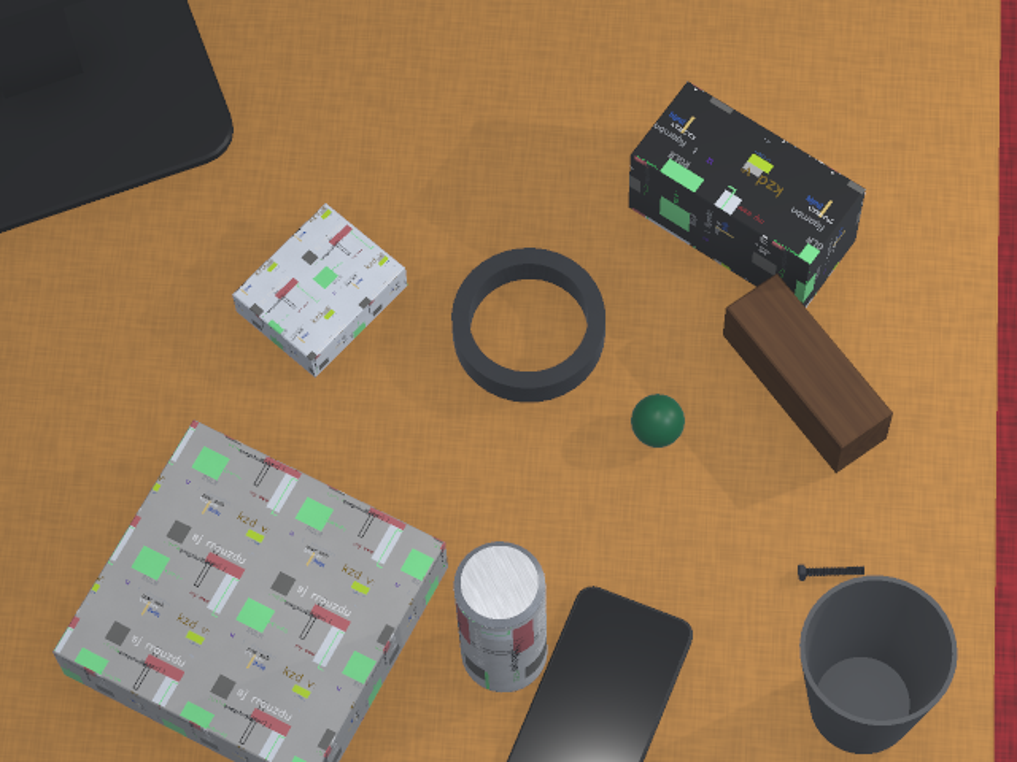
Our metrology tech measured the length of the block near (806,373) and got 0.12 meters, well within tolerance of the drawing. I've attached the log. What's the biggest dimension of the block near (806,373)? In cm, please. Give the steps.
Real span = 12.0 cm, as given
No estimate is needed, so the answer is 12.0 cm.
